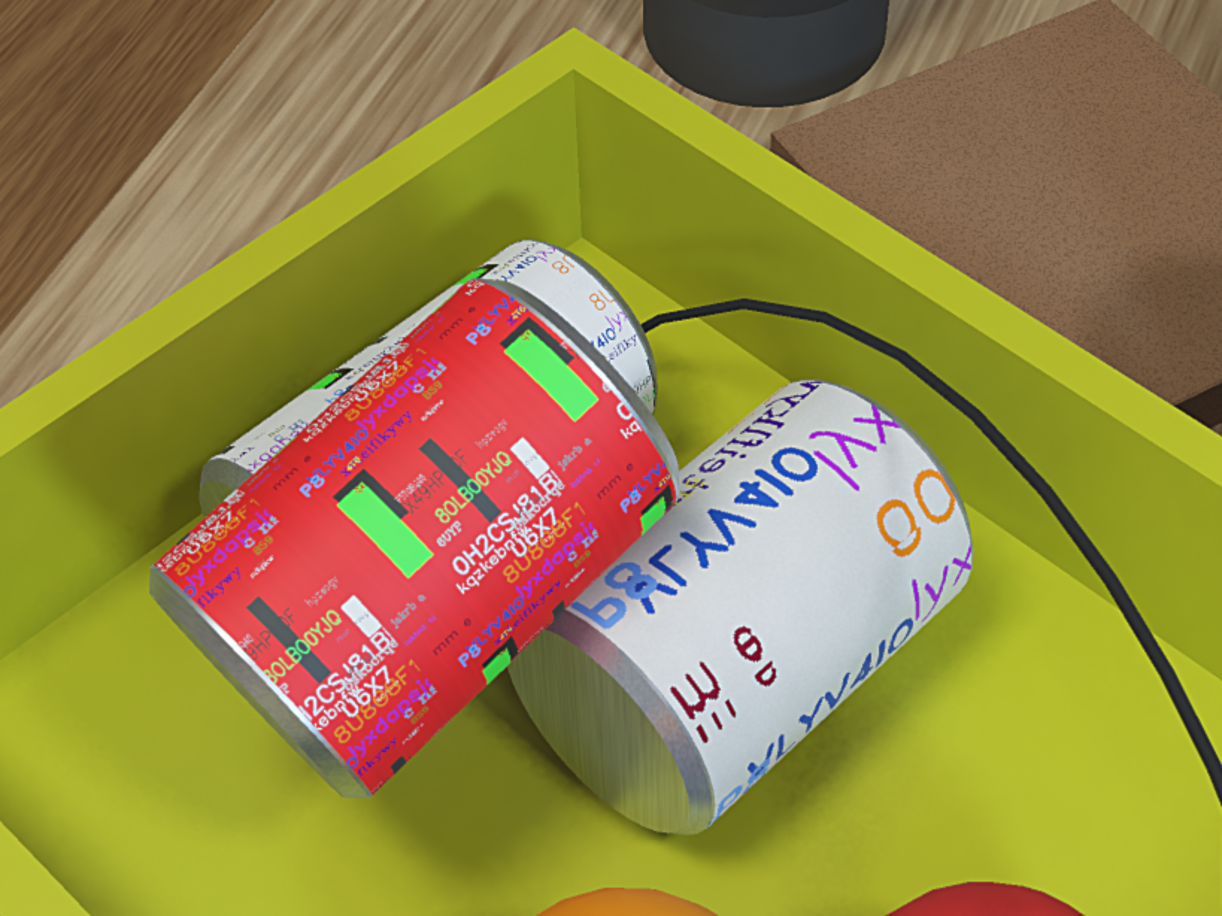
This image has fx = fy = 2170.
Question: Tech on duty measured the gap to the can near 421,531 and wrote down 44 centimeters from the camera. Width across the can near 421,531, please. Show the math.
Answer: Distance = 44.0 cm, as given
Edge pixels: (318, 416), (532, 641)
Span in pixels = sqrt((532 - 318)**2 + (641 - 416)**2) = 311 px
Actual span = distance * span in pixels / focal length = 44.0 * 311 / 2170 = 6.3 cm
